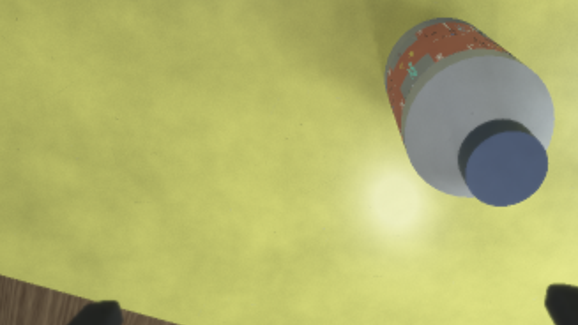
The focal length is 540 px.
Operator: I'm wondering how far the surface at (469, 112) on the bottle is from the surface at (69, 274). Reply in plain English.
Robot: The vector from the surface at (469, 112) on the bottle to the surface at (69, 274) has a length of 11.7 inches.
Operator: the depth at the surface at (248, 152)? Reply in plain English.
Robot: In camera coordinates, the surface at (248, 152) has a depth of 13.2 inches.
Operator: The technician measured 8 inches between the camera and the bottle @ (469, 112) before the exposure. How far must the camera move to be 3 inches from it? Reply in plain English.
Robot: Going by the figure you gave, it's 5 inches.
